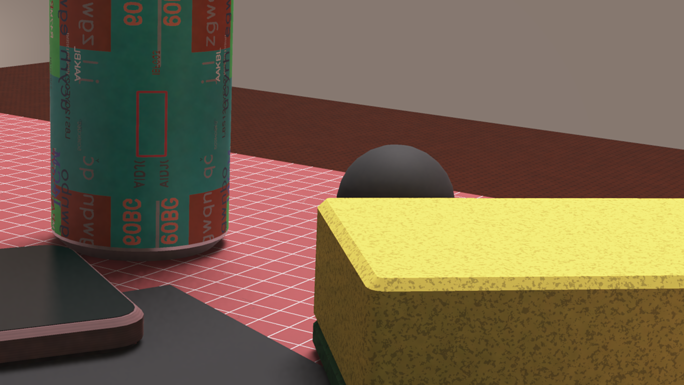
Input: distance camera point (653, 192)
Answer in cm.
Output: 395.4 cm.
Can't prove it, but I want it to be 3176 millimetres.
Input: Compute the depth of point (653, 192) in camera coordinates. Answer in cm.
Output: It's about 395.4 cm away.
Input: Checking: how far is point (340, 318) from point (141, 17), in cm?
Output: approx 12.6 cm
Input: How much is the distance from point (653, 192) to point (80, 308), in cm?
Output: Just about 378.8 cm.
